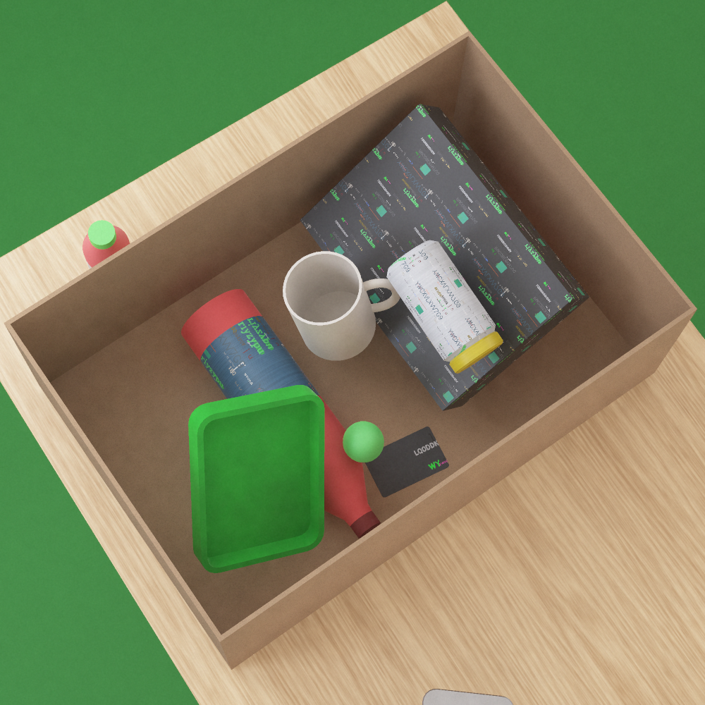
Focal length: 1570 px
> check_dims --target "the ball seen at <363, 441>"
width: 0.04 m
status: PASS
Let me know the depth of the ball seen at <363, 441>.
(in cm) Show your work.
True size = 4.0 cm, as given
Edges: (342, 442), (383, 442)
Size in pixels = 383 - 342 = 41 px
Distance = focal length * true size / size in pixels = 1570 * 4.0 / 41 = 153.2 cm
